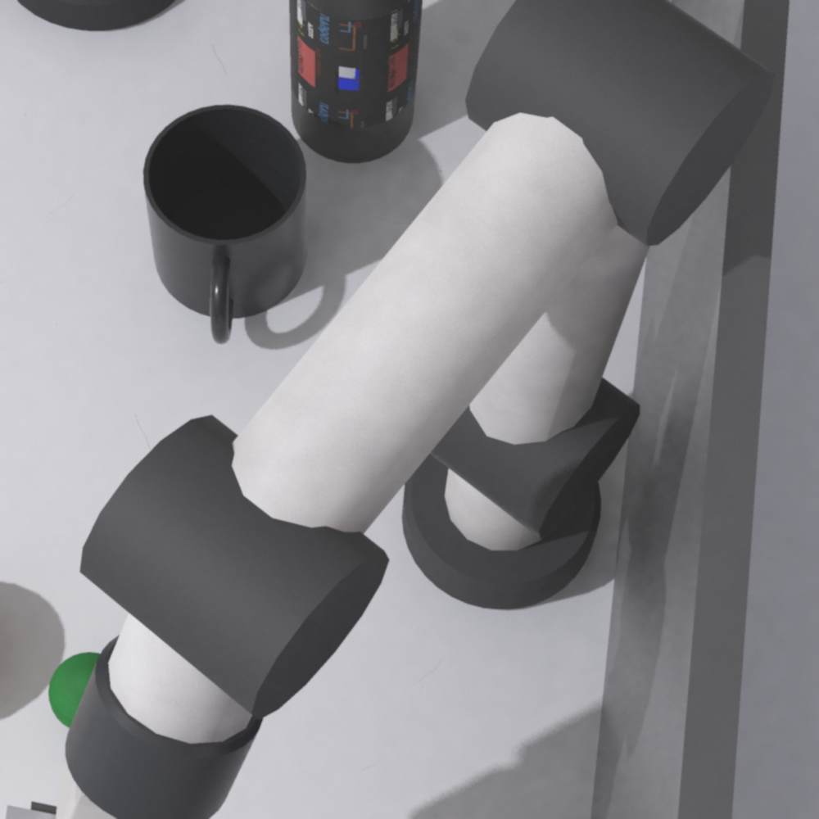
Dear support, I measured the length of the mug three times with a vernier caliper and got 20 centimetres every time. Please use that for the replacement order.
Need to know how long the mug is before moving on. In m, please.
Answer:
0.2m
